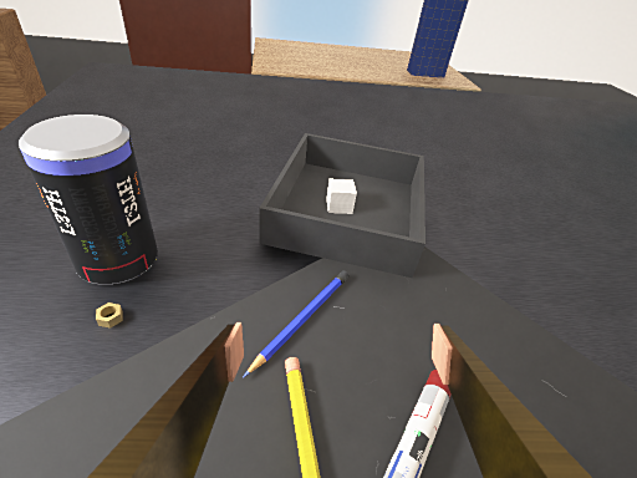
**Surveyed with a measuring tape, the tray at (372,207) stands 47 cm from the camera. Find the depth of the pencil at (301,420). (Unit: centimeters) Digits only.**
25

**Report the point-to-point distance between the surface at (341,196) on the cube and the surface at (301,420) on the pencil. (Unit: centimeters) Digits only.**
25.8

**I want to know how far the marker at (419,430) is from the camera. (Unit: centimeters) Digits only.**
24.5

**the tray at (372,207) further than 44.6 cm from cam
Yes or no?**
yes

